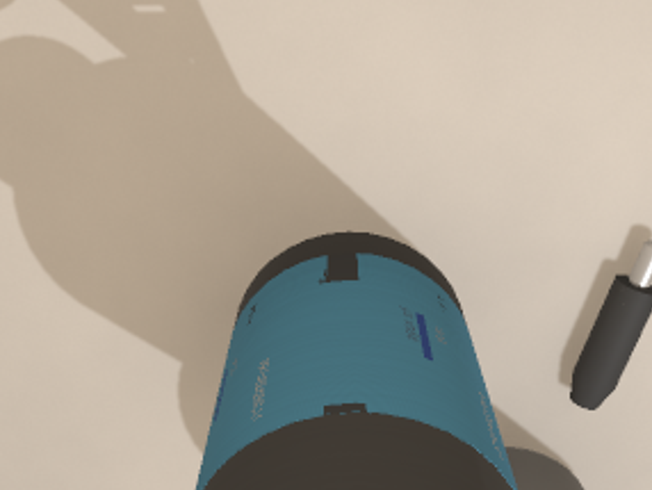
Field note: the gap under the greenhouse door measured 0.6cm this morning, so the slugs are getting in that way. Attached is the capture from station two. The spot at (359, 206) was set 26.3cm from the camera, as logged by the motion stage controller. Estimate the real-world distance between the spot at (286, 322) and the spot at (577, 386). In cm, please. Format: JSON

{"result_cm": 10.3}

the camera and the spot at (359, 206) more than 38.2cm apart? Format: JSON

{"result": false}

